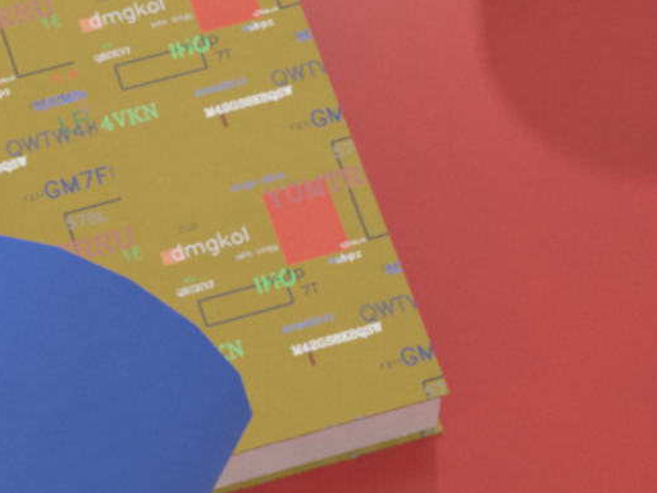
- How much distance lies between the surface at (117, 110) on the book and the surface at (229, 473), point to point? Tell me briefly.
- roughly 115 mm
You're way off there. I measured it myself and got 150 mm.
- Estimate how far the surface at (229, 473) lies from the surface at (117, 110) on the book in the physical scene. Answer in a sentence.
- It comes to 150 mm.
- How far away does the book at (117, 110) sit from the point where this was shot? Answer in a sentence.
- That's 1541 mm.
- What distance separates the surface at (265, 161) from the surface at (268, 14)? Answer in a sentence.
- It comes to 66 mm.
